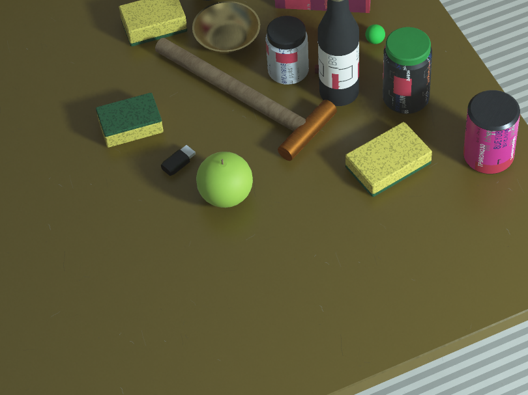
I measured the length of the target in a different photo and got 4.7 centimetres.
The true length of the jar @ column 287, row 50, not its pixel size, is 11 centimetres.
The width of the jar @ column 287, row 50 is 6 centimetres.
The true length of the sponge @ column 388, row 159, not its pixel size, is 11 centimetres.
